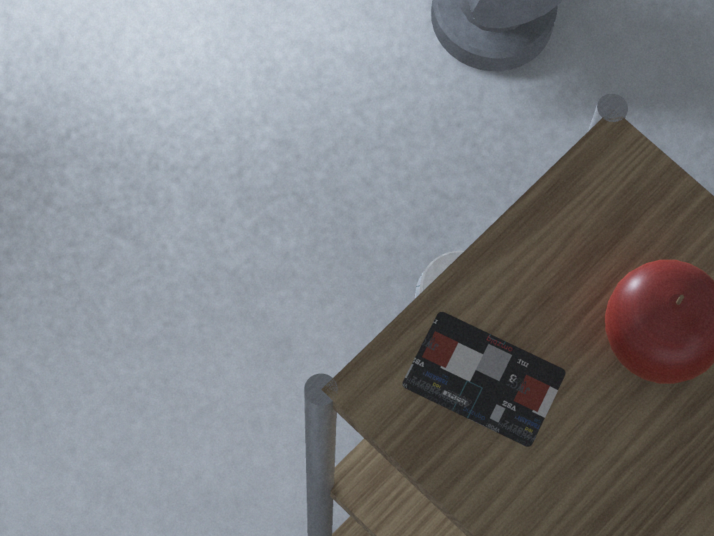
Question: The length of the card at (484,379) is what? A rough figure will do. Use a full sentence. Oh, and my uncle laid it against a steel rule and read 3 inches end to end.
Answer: The span of the card at (484,379) along its longest direction is 3 inches.

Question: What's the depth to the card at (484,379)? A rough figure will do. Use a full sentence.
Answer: The camera depth at the card at (484,379) is 37 inches.

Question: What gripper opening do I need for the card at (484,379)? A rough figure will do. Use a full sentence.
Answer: The card at (484,379) measures 2 inches across.

